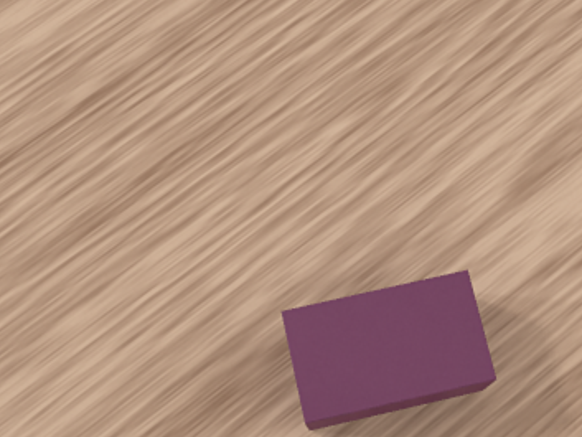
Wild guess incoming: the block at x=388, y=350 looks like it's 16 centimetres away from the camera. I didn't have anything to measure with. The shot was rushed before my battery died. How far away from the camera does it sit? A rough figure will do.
22 centimetres.

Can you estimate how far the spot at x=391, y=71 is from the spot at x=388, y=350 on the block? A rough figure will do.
9 centimetres.

